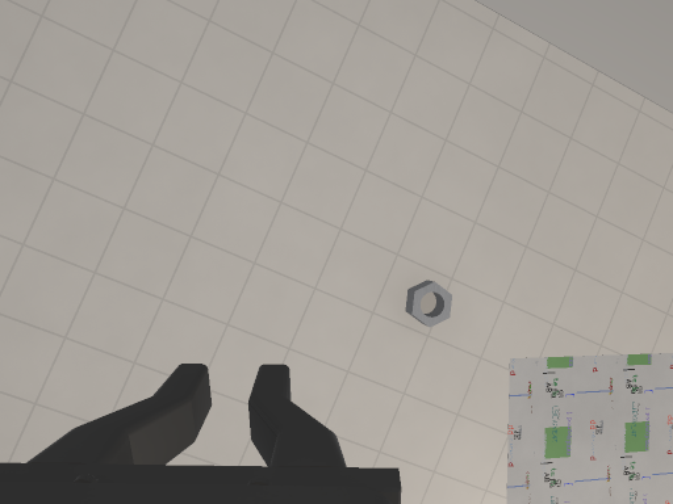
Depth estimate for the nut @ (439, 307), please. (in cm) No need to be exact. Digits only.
38
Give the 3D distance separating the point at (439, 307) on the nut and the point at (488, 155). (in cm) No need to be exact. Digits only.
14
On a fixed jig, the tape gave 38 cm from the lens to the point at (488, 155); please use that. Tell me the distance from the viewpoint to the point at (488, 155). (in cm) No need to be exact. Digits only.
38
